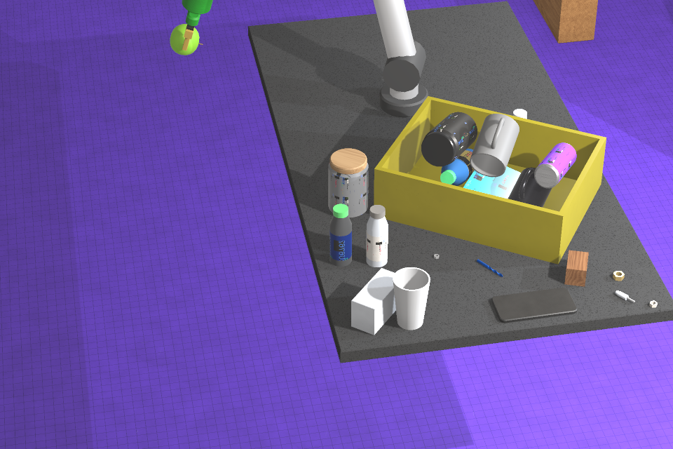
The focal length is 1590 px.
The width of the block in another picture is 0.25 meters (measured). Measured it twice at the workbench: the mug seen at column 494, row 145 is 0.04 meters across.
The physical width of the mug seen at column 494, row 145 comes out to 0.04 meters.
